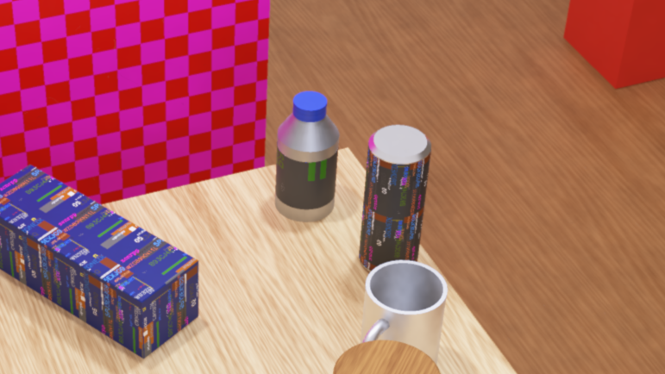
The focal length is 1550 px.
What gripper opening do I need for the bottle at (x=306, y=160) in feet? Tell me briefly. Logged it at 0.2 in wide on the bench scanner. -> About 0.2 ft, going by the photo. Is 0.2 in a typo?
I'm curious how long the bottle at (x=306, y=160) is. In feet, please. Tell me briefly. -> It measures roughly 0.4 ft.
